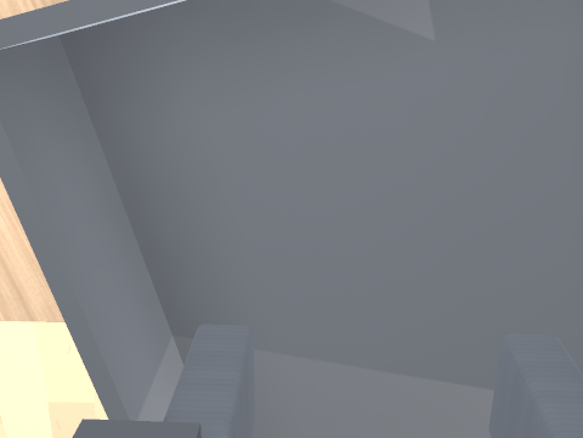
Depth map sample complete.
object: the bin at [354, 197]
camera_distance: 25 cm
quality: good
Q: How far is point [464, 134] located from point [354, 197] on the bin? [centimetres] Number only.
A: 4.9
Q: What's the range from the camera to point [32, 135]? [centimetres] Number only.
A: 19.4
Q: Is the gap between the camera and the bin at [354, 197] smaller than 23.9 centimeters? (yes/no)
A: No
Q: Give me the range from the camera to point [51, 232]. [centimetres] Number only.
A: 19.2
